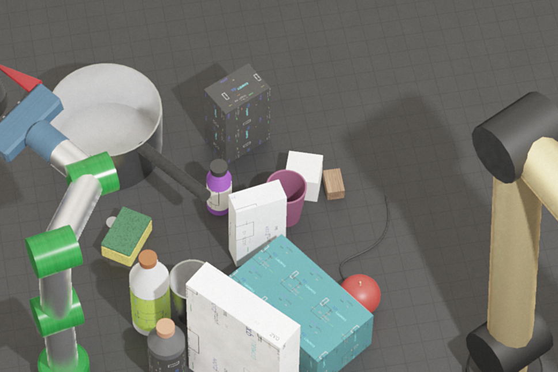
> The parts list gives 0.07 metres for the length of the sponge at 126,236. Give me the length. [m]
0.07 metres.
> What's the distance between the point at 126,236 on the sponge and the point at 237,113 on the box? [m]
0.21 metres.
